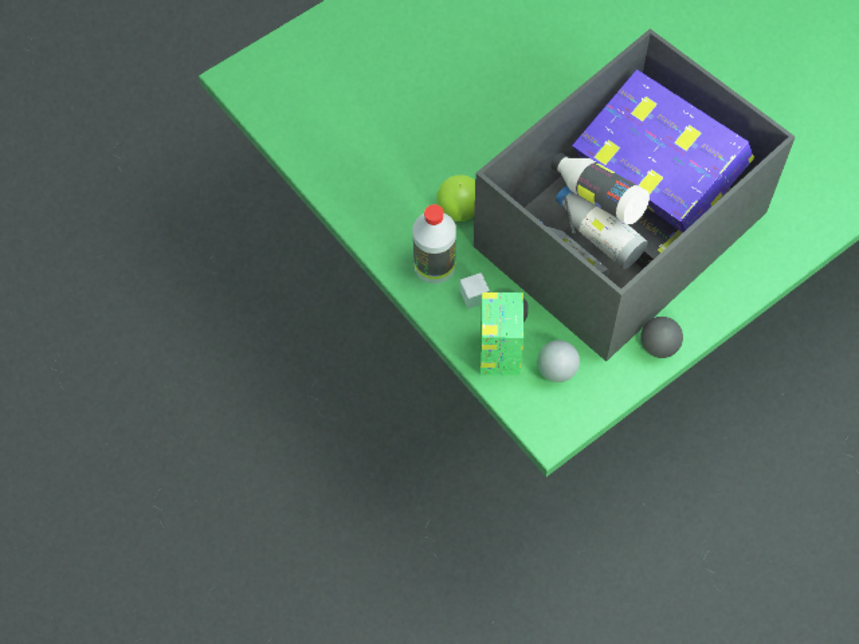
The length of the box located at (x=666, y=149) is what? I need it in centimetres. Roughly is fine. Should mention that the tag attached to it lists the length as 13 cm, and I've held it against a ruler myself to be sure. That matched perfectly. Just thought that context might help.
13
